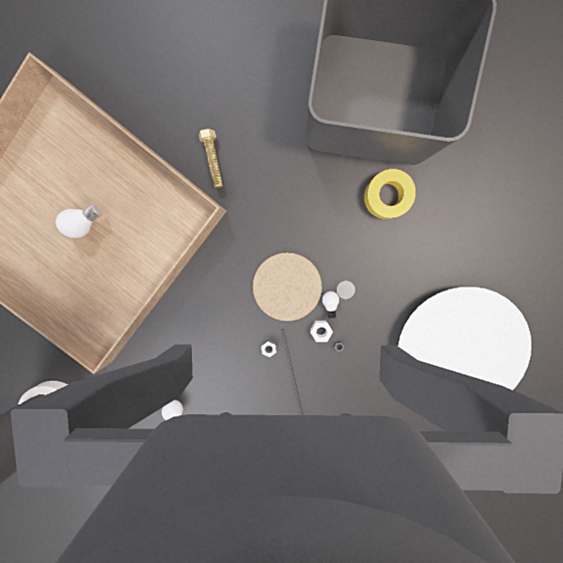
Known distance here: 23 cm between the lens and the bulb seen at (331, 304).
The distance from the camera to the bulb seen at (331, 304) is 23 cm.
